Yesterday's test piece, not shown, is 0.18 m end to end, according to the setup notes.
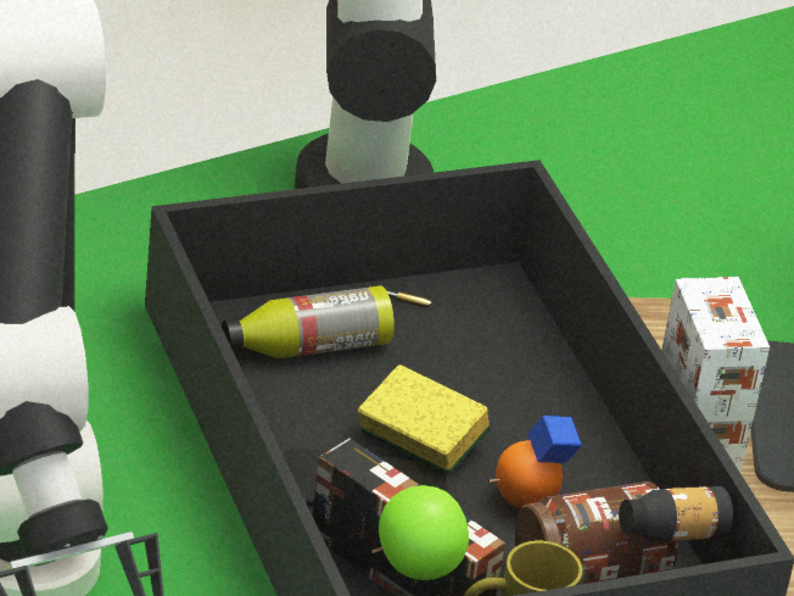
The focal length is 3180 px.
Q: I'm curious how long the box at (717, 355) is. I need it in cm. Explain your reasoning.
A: Distance: about 292.9 cm
Edges: (685, 279), (751, 427)
Size in pixels = sqrt((751 - 685)^2 + (427 - 279)^2) = 162 px
True size = distance * size in pixels / focal length = 292.9 * 162 / 3180 = 14.9 cm
